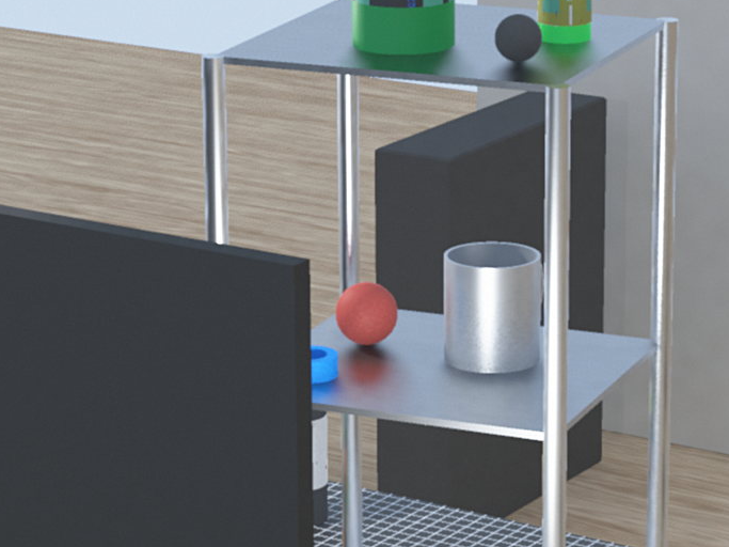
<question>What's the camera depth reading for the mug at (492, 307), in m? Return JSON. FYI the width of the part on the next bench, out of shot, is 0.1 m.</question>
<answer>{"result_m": 2.77}</answer>
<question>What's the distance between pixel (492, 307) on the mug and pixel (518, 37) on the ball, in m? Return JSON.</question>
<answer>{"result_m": 0.28}</answer>
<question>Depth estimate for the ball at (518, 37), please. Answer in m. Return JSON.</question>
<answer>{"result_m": 2.6}</answer>
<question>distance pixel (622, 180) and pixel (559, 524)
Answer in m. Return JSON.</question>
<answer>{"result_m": 2.94}</answer>
